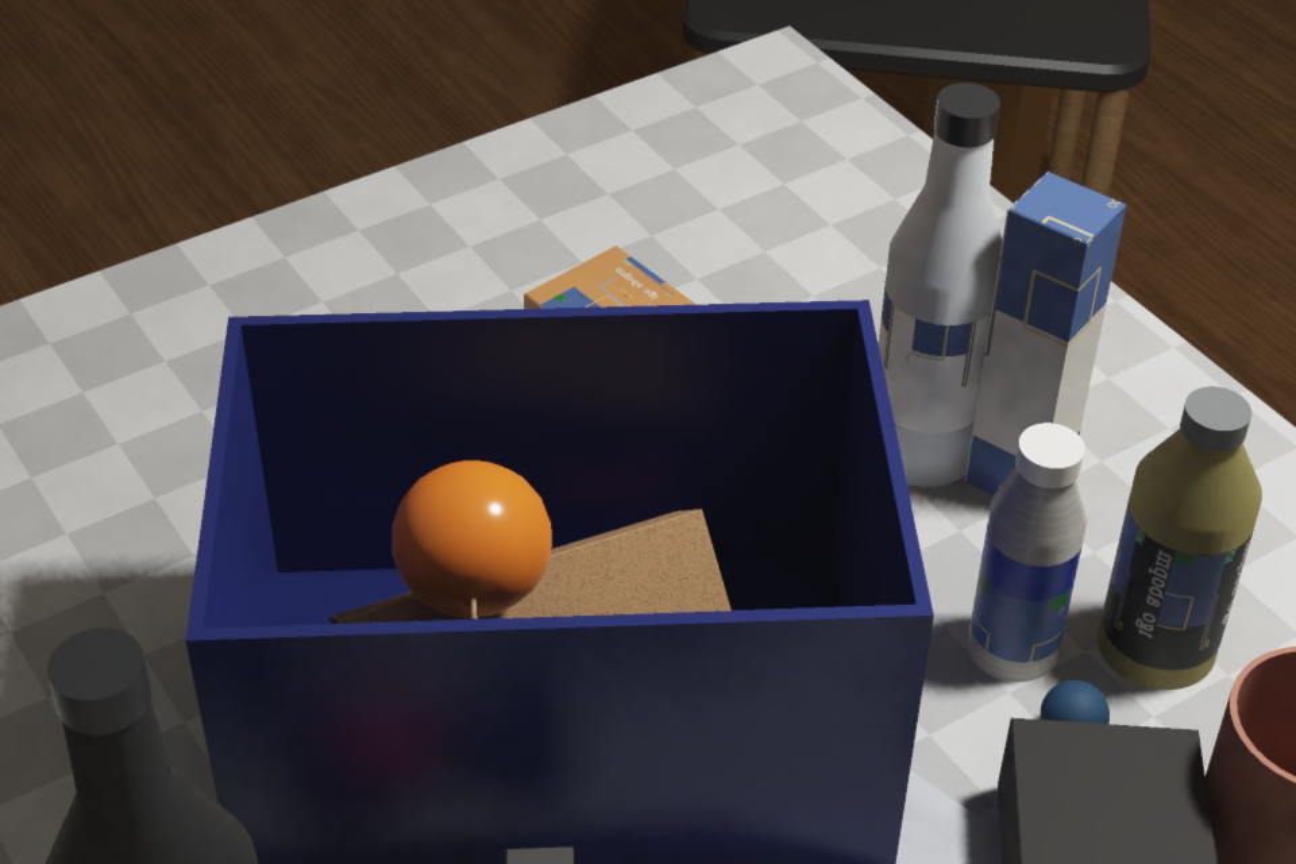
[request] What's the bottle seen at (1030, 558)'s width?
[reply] 4.5 cm
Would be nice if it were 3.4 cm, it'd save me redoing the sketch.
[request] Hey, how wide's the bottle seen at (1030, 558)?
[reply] 4.5 cm
